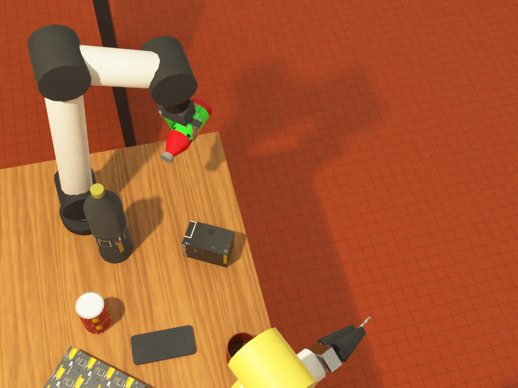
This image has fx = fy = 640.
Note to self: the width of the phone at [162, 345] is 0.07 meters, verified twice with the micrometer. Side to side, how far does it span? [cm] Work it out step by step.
Real span ≈ 7.0 cm (given)
No estimate is needed, so the answer is 7.0 cm.
